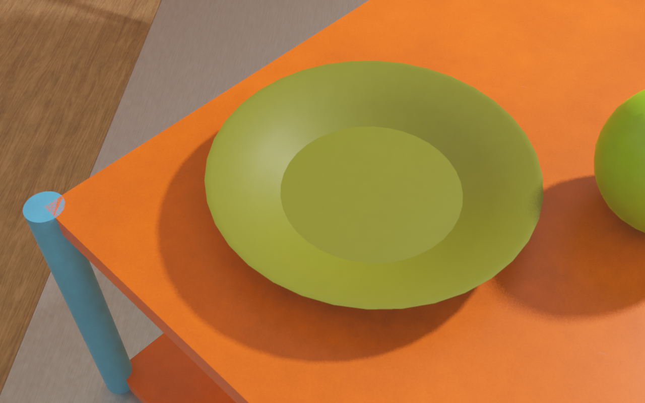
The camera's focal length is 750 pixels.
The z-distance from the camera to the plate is 0.364 metres.
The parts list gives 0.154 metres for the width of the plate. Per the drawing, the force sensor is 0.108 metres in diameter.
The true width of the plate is 0.154 metres.
